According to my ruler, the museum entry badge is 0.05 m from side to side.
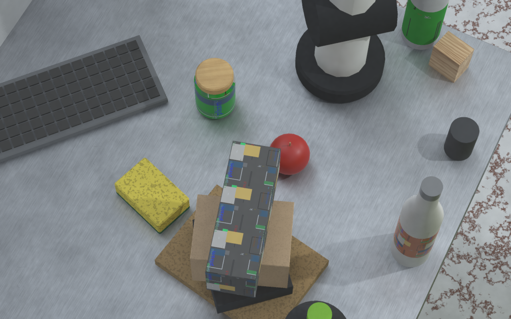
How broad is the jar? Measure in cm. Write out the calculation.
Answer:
Distance ≈ 186.4 cm
Edges: (194, 88), (235, 88)
Size in pixels = 235 - 194 = 41 px
Focal length ≈ 1210 px
Physical size = distance * size in pixels / focal length = 186.4 * 41 / 1210 = 6.3 cm
